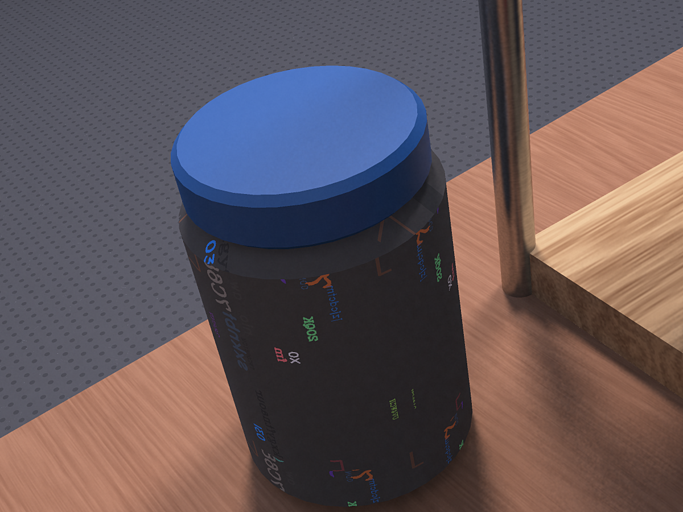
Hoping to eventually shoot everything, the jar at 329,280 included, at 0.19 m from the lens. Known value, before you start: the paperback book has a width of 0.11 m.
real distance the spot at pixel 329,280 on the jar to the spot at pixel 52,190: 1.527 m
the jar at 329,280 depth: 0.23 m
